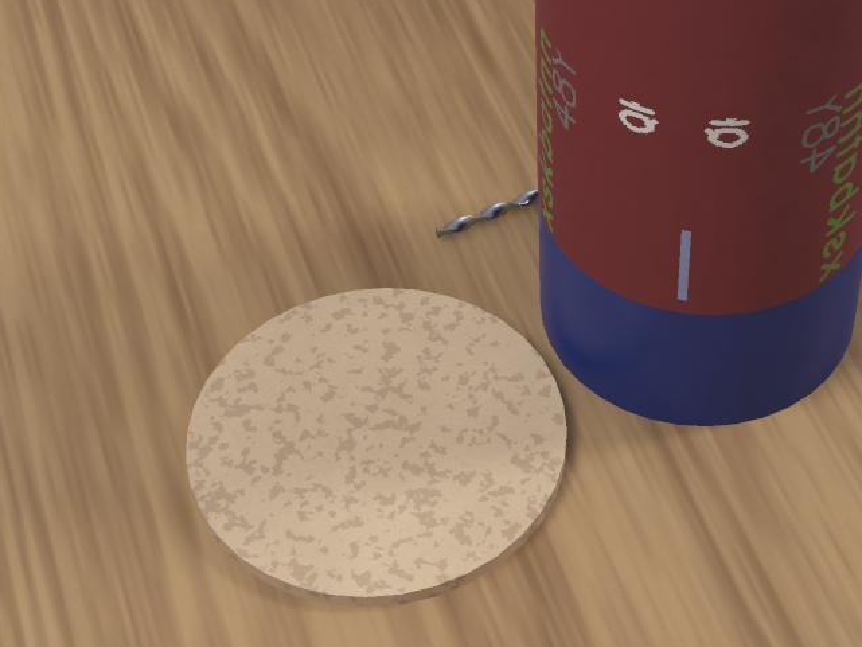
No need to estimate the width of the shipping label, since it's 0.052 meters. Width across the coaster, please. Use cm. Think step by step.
Distance: about 46.7 cm
Edges: (187, 447), (565, 447)
Span in the image = 565 - 187 = 378 px
Focal length: about 2070 px
True span = distance * span in the image / focal length = 46.7 * 378 / 2070 = 8.5 cm
